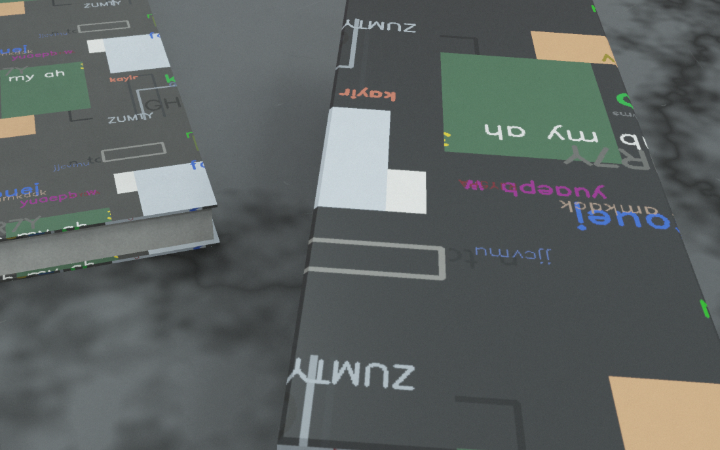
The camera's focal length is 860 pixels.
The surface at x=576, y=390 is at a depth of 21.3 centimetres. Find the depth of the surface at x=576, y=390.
21.3 centimetres.
